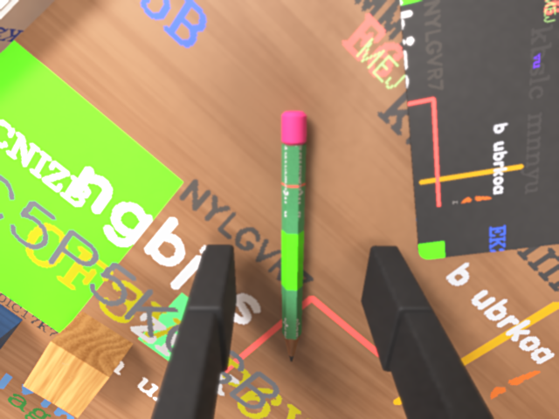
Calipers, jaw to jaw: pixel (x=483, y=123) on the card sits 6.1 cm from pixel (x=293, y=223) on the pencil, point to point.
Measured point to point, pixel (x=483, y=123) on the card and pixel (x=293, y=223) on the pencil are 6.1 cm apart.
